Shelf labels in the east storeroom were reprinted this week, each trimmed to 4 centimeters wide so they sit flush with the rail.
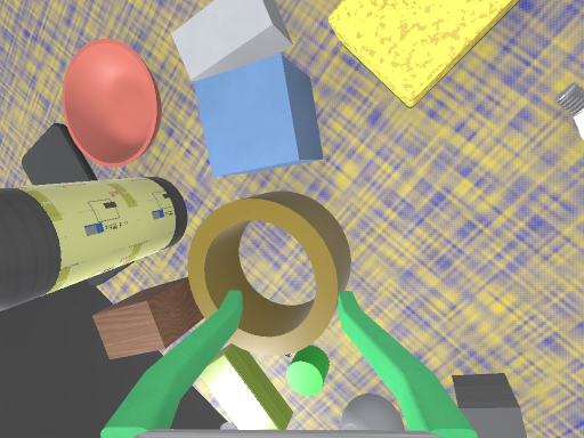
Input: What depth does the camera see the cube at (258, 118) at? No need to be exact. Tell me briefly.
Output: Approximately 18 centimeters.
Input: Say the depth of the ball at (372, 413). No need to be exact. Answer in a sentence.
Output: The ball at (372, 413) sits about 21 centimeters away.
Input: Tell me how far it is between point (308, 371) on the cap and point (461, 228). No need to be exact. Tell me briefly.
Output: 14 centimeters or so.
